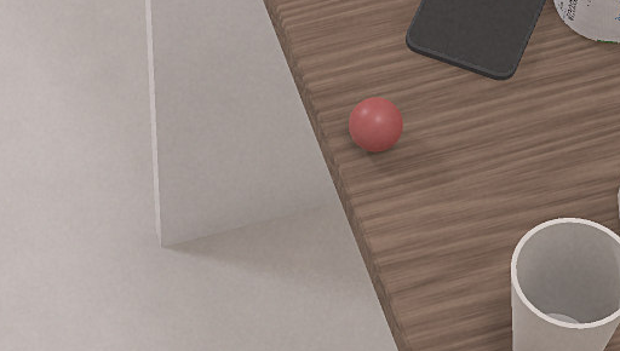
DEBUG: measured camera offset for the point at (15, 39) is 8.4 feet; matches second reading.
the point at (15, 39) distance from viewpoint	8.4 feet
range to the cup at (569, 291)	4.7 feet
